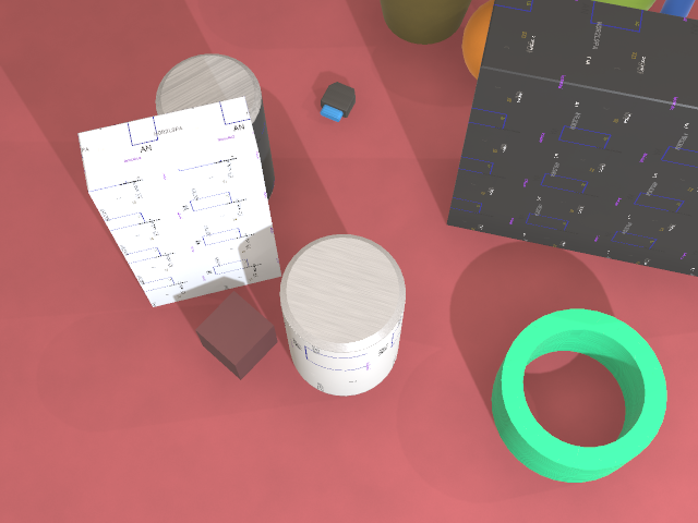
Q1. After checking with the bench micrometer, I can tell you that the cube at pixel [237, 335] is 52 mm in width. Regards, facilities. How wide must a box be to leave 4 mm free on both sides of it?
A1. 60 mm

